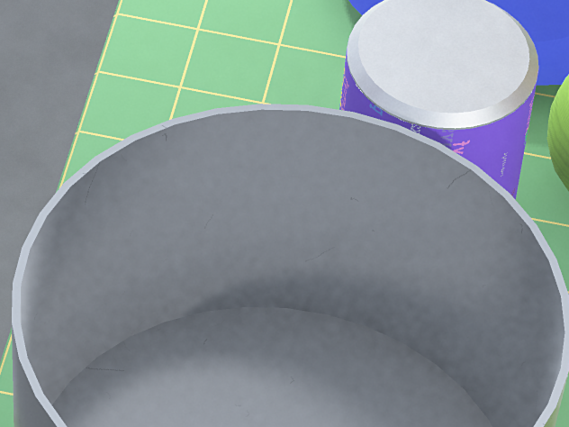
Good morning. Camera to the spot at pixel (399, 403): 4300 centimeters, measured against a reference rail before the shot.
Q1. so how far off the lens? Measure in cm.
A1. Roughly 136 centimeters. The 4300 centimeters figure must have the wrong number or unit.

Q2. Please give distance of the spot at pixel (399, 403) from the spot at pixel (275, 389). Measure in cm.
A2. 5 centimeters

